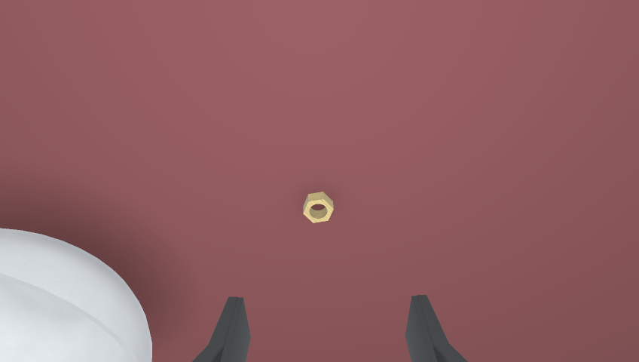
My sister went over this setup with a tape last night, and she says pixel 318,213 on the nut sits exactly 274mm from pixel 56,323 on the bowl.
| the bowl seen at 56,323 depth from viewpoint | 307mm |
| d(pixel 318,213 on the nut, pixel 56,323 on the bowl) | 274mm |
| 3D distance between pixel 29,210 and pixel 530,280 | 424mm |
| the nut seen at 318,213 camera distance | 252mm |
